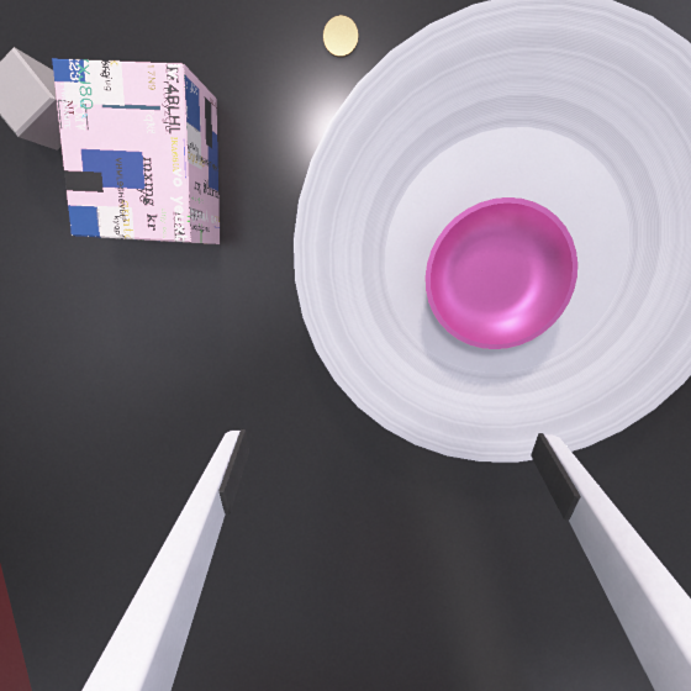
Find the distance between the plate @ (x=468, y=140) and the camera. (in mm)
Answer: About 221 mm
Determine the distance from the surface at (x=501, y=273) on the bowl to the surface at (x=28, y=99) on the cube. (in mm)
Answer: About 278 mm
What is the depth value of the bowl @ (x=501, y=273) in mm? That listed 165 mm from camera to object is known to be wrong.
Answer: About 234 mm
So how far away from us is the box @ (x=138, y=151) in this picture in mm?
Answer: About 193 mm
